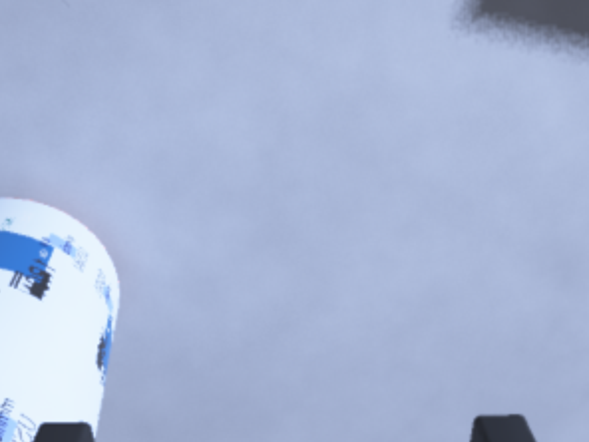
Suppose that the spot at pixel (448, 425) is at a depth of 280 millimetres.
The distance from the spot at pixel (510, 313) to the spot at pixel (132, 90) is 163 millimetres.
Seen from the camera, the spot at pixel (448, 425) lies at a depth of 280 millimetres.
